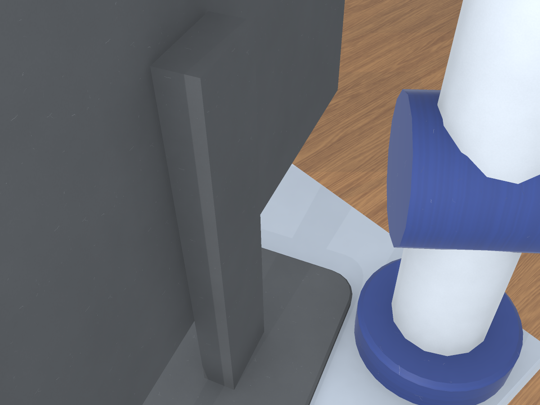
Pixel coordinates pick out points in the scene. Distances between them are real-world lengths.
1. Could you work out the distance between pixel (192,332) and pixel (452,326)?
around 0.201 m
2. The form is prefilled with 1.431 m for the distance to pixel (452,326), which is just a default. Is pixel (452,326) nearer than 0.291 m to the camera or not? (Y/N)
N
